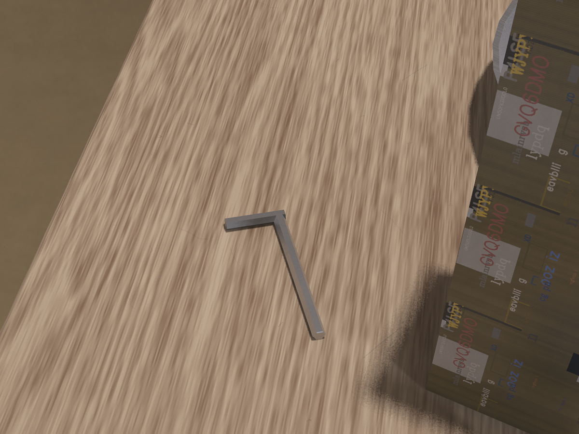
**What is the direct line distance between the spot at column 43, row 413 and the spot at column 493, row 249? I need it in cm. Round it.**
19 centimeters

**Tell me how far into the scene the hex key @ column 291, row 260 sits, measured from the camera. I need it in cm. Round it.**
46 centimeters

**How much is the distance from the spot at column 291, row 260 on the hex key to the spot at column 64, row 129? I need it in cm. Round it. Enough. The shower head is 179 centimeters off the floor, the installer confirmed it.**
115 centimeters

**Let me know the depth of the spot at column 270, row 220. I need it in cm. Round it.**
47 centimeters

